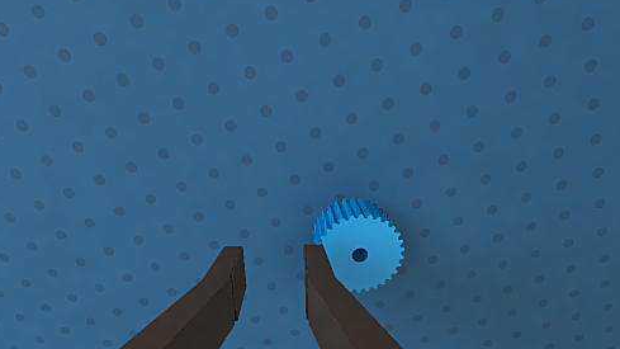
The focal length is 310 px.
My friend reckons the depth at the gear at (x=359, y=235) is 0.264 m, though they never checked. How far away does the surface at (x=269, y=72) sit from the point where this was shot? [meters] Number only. 0.13
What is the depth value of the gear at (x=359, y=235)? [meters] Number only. 0.131
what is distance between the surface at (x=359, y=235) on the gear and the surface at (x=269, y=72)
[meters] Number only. 0.078
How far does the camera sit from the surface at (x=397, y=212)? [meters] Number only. 0.151
